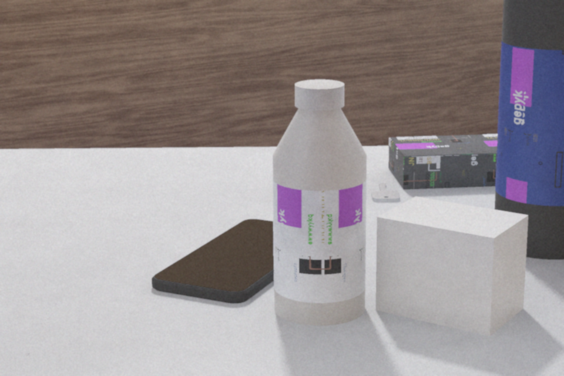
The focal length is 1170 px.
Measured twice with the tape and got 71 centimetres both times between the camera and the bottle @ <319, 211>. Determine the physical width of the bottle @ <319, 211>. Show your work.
Distance from the camera = 71.0 cm (from the question)
Edge pixels: (273, 202), (366, 202)
Size in the image = 366 - 273 = 93 px
Physical size = distance from the camera · size in the image / focal length = 71.0 · 93 / 1170 = 5.6 cm
